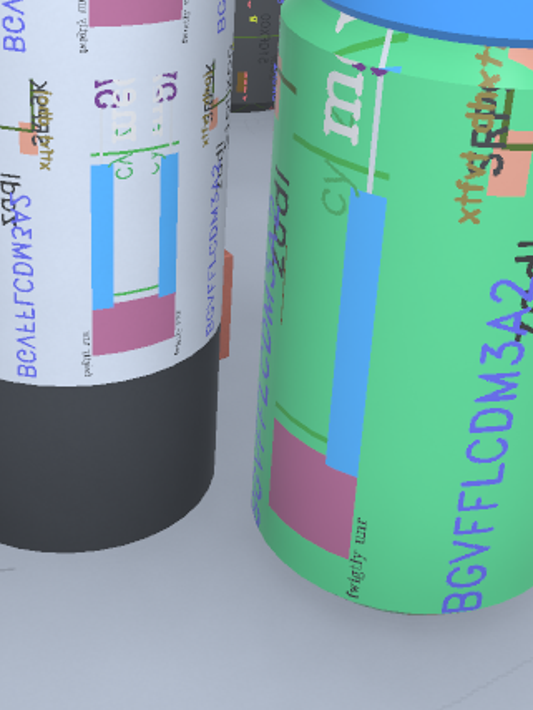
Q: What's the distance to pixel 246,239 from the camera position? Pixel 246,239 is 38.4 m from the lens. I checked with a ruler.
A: About 38.4 cm, going by the photo. Is 38.4 m a typo?
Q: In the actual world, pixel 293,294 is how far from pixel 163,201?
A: 2.9 cm
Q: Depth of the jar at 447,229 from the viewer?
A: 19.6 cm
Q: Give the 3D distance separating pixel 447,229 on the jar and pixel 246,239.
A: 19.2 cm
